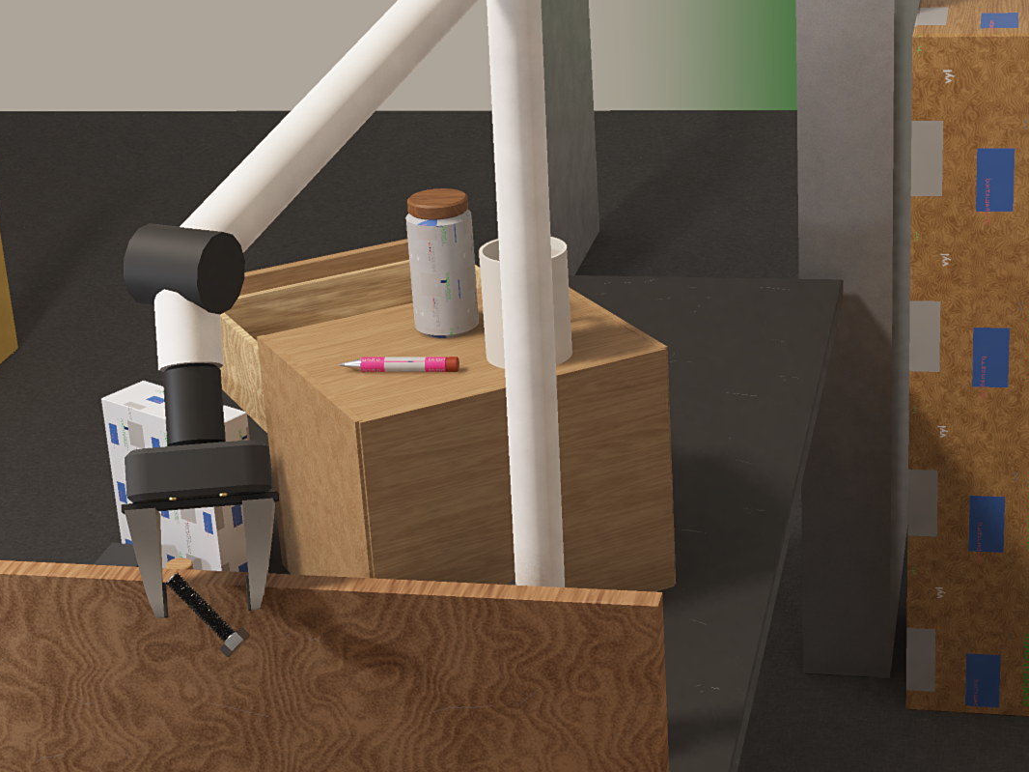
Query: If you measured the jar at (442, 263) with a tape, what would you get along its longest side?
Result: Roughly 0.15 metres
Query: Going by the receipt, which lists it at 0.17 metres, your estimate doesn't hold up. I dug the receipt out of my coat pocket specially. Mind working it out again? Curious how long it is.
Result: 0.17 metres
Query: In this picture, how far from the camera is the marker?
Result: Roughly 2.41 metres
